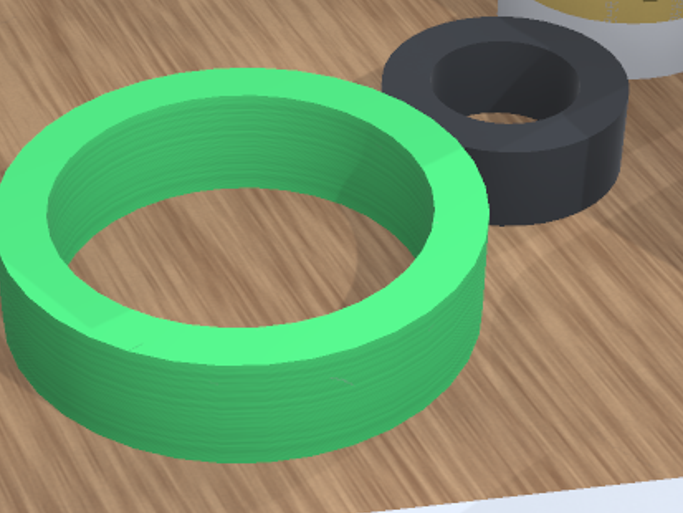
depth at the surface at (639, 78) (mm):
504
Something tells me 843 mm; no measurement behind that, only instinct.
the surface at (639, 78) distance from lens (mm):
504
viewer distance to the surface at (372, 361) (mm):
395
